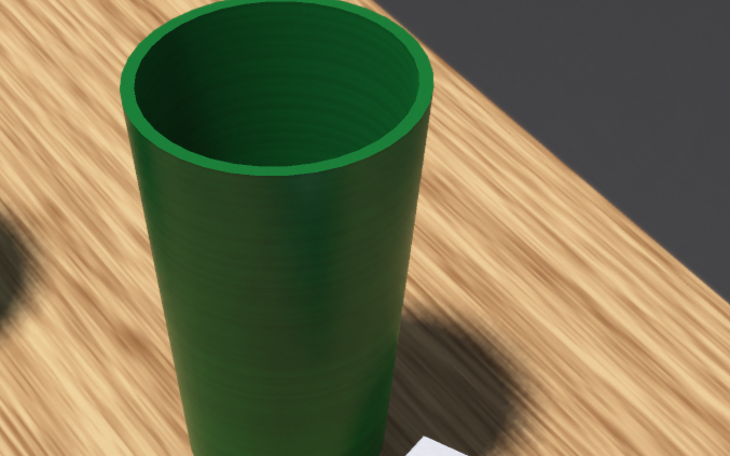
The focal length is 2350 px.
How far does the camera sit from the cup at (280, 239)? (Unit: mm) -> 473
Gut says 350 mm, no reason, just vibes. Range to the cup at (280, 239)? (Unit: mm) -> 473
